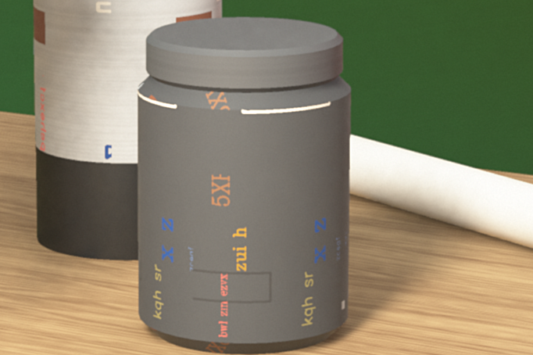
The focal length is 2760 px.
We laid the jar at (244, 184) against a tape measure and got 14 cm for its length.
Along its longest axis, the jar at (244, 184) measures 14 cm.
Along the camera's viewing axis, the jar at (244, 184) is 108 cm out.
